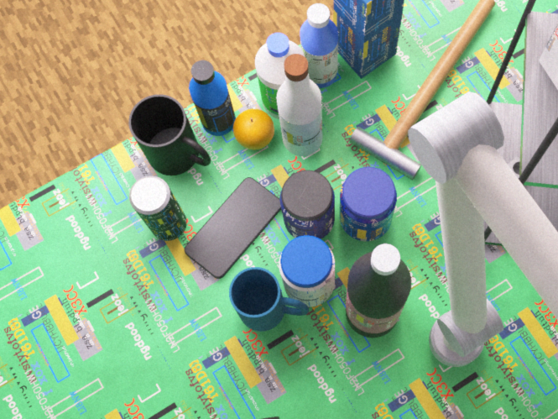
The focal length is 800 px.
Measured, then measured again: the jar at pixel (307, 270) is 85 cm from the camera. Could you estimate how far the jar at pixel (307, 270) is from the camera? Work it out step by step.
Depth: about 85.0 cm (as stated)
Answer: 85.0 cm
